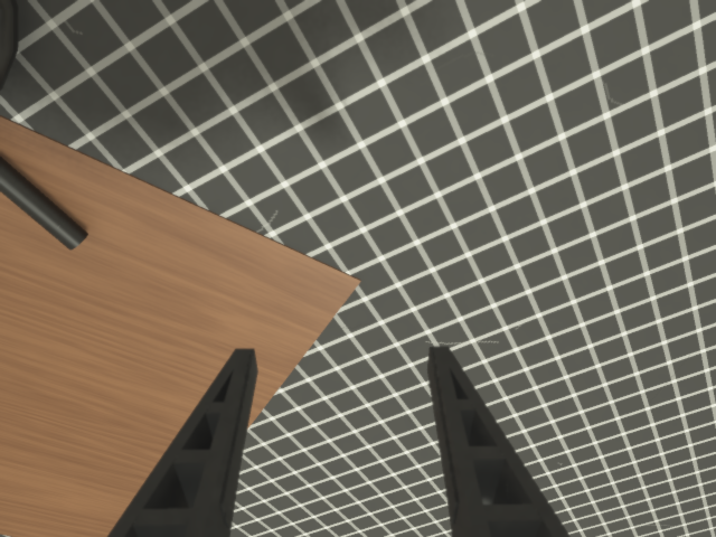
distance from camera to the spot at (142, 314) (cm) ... 17.4
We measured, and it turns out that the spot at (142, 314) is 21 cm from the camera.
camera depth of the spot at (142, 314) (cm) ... 21
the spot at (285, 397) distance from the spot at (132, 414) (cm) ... 7.1
